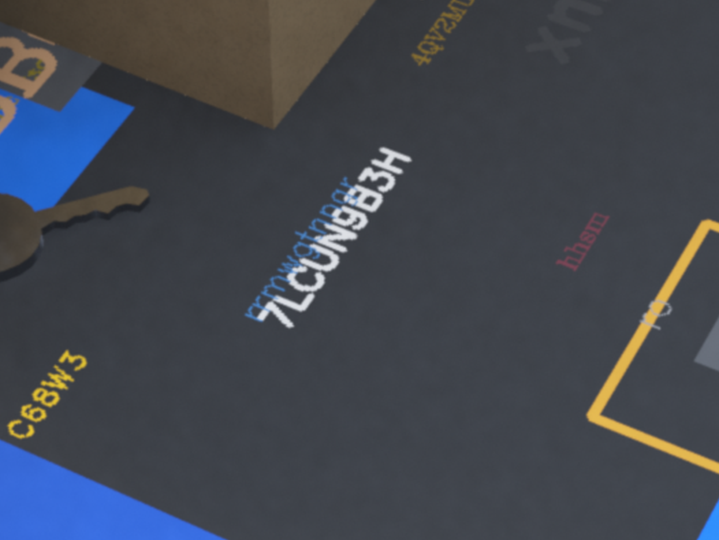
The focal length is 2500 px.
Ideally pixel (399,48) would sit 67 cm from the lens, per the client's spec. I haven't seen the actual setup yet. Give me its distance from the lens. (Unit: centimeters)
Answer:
Maybe 58.7 centimetres.
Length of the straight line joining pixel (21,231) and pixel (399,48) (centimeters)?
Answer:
They're about 10.3 centimetres apart.
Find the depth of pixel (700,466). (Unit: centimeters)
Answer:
It's about 50.7 centimetres away.
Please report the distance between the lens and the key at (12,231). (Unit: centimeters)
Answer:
54.5 centimetres, roughly.
